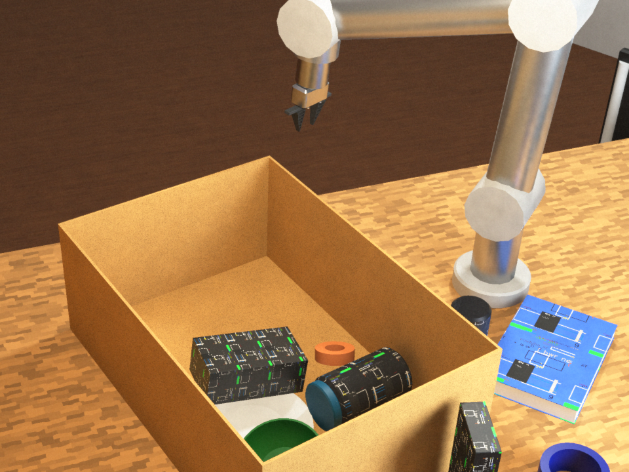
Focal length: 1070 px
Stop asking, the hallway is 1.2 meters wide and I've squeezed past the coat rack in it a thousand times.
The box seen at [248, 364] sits 1.6 meters from the camera.
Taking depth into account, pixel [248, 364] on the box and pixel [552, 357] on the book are 0.5 meters apart.
